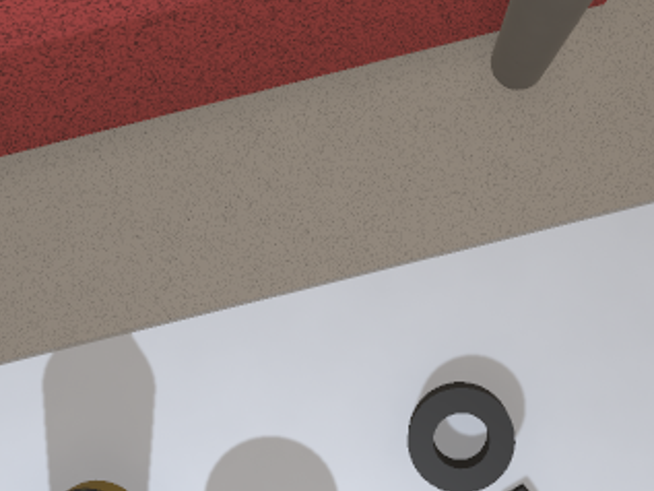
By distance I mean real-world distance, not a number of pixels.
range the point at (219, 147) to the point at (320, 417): 35 inches.
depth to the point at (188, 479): 17 inches.
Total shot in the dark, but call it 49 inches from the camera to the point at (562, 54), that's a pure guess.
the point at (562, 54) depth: 47 inches.
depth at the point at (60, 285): 51 inches.
